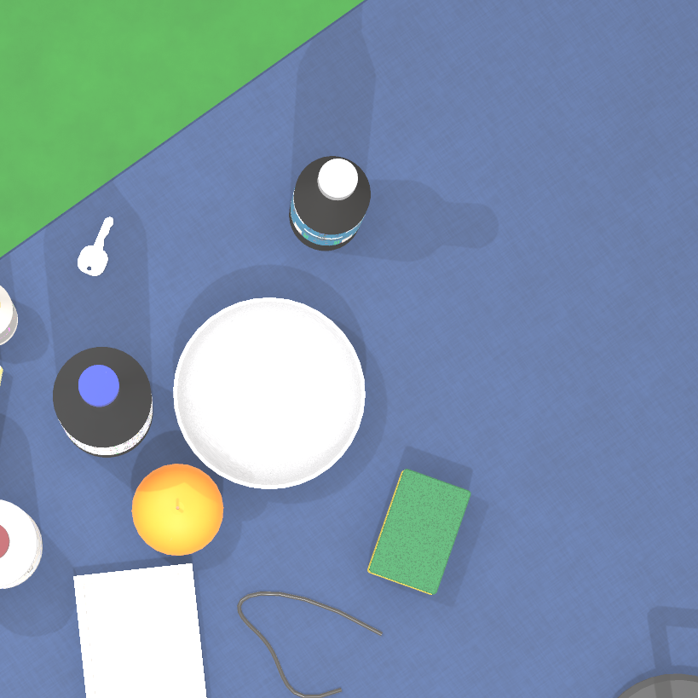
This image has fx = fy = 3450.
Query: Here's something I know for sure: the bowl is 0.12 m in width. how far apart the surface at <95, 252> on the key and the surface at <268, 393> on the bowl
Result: 0.14 m
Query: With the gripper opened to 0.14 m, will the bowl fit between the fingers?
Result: Yes
